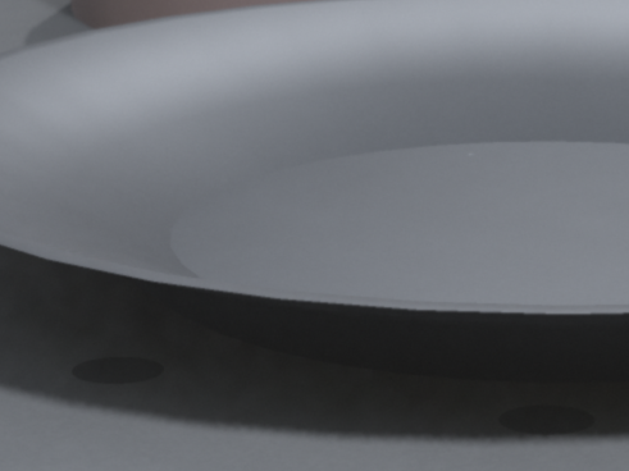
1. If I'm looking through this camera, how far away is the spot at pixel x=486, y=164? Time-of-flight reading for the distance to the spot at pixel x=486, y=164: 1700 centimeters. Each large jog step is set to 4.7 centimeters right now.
About 47.3 centimeters, going by the photo. Is 1700 centimeters a typo?
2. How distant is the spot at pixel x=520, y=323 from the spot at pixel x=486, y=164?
Around 10.7 centimeters.
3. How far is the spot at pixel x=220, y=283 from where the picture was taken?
Around 36.5 centimeters.
